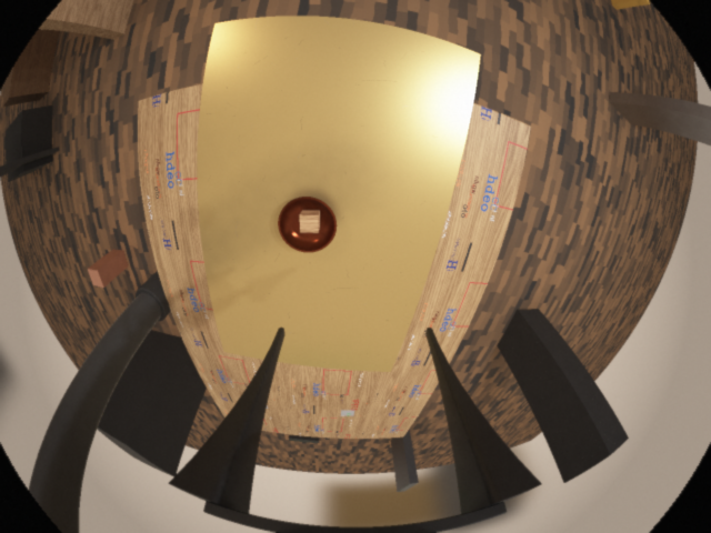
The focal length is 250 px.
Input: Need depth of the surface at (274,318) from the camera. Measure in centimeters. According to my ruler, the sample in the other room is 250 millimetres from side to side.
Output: 43.6
